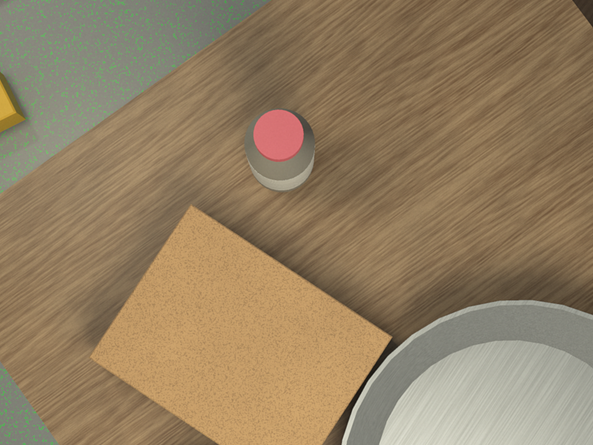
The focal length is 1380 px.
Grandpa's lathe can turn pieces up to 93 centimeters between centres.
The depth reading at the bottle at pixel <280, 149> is 82.8 centimeters.
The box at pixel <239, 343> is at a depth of 91.1 centimeters.
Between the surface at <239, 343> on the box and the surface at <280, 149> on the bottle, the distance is 15.1 centimeters.
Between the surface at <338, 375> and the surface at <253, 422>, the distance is 6.3 centimeters.
